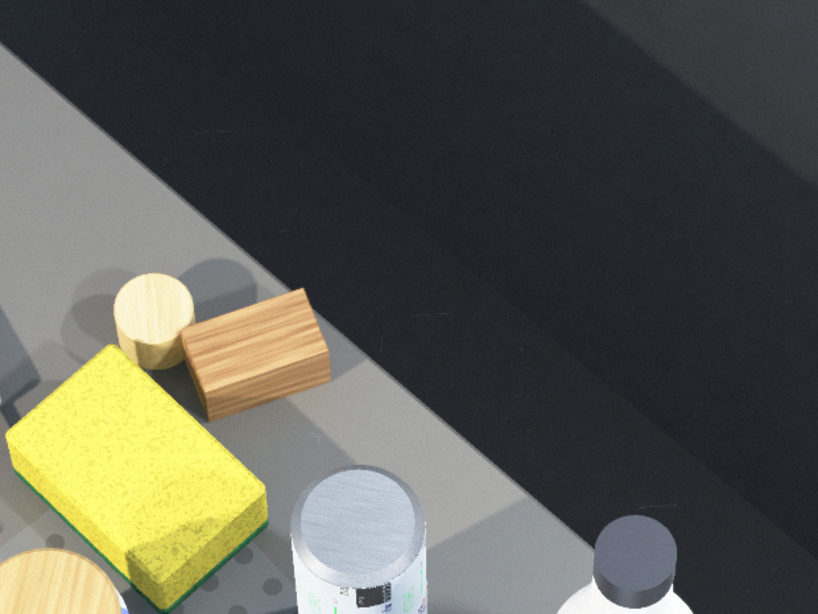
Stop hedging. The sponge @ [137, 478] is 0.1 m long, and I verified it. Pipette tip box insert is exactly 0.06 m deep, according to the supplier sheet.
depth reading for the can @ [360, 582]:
1.47 m
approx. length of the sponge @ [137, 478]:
0.1 m
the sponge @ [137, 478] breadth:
0.07 m
